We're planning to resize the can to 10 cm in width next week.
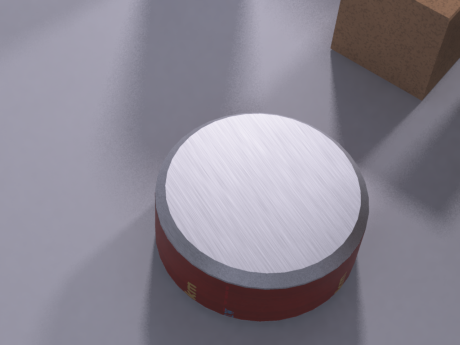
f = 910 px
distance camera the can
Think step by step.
True size ≈ 8.3 cm
Edge pixels: (155, 217), (367, 217)
Size in pixels = 367 - 155 = 212 px
Depth = focal length × true size / size in pixels = 910 × 8.3 / 212 = 35.6 cm
